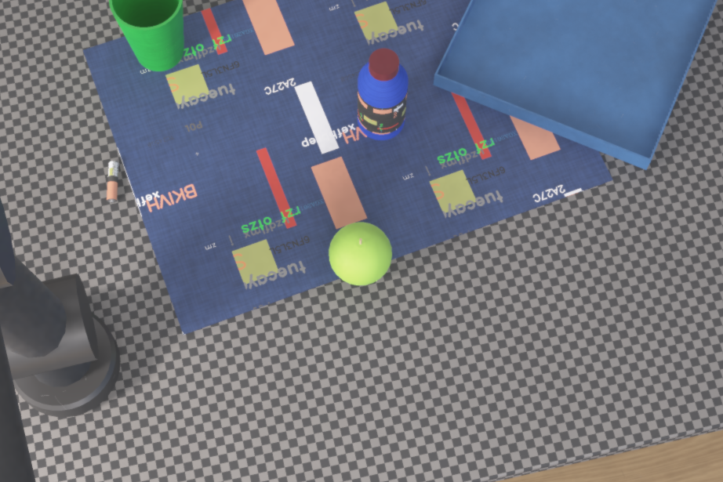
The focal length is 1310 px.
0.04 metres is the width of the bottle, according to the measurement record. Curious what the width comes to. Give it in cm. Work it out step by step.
True size = 4.0 cm, as given
No estimate is needed, so the answer is 4.0 cm.
